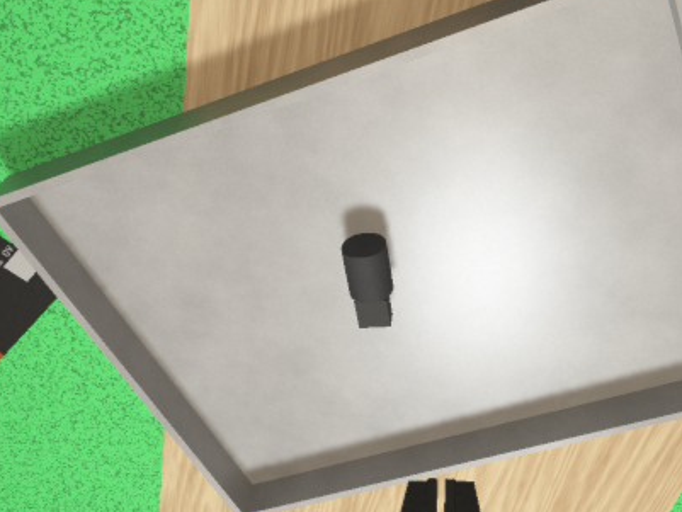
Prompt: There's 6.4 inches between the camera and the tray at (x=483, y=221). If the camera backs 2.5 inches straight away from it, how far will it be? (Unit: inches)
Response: 8.9 inches.

